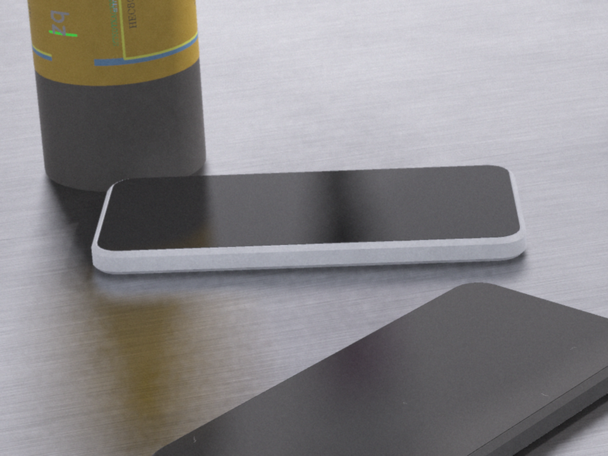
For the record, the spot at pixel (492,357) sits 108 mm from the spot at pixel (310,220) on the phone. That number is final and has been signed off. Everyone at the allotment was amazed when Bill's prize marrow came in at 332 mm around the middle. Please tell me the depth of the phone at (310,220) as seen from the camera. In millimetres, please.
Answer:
621
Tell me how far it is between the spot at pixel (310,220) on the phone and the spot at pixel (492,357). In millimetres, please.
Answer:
108
